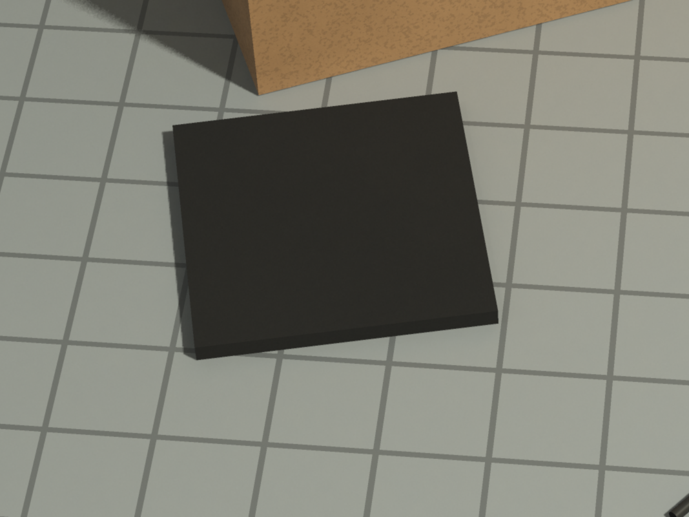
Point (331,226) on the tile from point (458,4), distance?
Looks like 10.7 centimetres.

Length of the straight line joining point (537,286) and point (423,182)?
About 6 centimetres, straight-line.

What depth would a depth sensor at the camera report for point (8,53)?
Depth: 113 centimetres.

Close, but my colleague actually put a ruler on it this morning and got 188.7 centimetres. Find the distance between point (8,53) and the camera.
188.7 centimetres.

